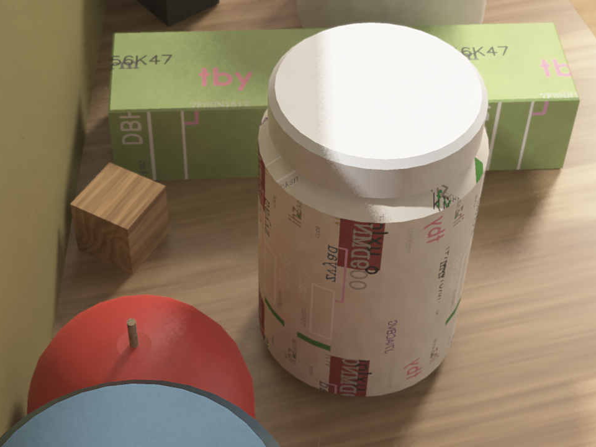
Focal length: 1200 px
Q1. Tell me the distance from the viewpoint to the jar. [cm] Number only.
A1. 33.2

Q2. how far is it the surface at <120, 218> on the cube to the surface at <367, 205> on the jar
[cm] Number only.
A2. 12

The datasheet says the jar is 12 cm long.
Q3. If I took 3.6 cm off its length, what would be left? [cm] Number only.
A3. 8.4

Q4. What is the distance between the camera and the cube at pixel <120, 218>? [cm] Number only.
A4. 42.2

